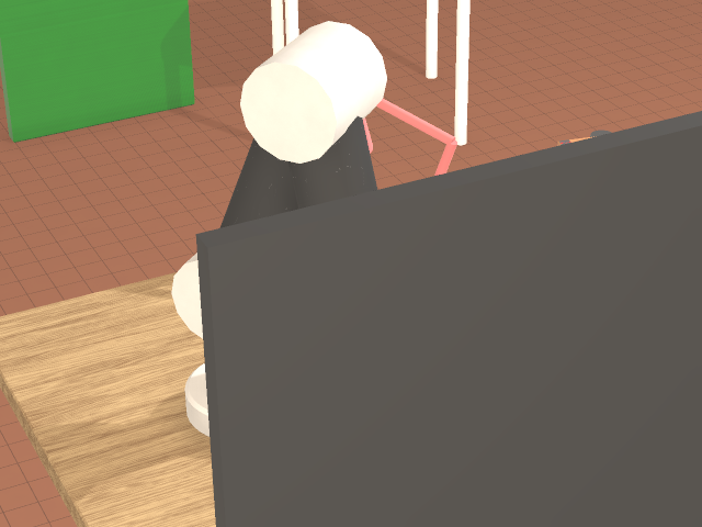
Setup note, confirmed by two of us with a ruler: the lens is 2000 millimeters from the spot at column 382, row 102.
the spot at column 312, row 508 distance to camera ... 1191 millimeters.
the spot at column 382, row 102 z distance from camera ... 2000 millimeters.
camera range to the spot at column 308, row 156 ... 1554 millimeters.
